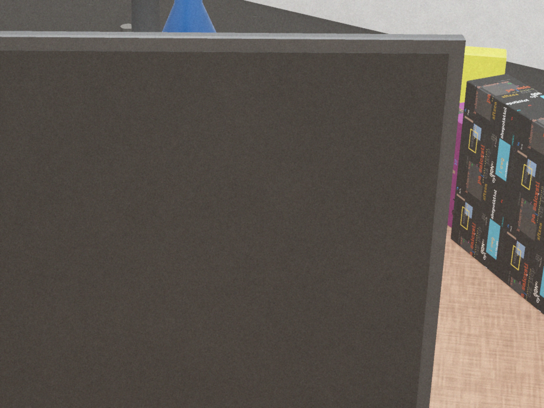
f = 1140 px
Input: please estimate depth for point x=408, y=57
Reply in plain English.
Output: Roughly 655 mm from the viewpoint.
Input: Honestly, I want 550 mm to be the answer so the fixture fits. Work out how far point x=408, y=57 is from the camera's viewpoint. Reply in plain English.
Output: About 655 mm.
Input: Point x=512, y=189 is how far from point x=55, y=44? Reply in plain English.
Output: They're about 649 mm apart.
